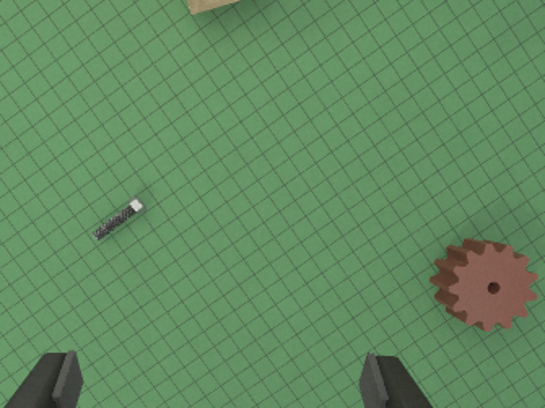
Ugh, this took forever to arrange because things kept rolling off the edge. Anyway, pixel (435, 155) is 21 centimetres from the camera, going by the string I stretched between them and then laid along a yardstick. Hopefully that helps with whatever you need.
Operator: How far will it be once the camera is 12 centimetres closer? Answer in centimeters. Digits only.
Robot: 9
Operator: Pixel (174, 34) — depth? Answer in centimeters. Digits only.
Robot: 19.7
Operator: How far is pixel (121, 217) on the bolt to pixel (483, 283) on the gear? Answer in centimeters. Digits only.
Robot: 15.2
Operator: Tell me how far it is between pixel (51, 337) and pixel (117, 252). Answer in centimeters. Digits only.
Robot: 4.9
